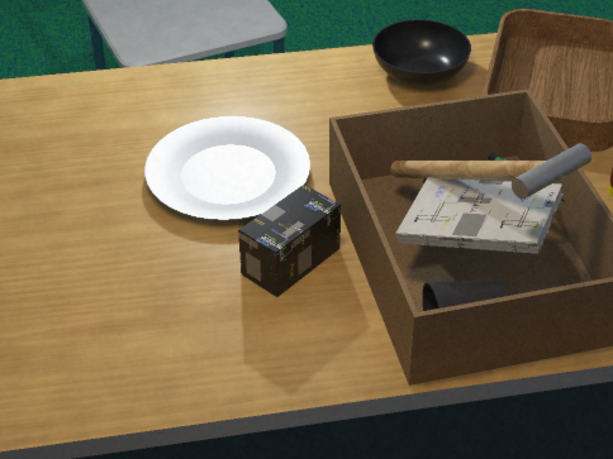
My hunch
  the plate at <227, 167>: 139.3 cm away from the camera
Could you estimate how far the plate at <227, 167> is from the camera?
171.7 cm

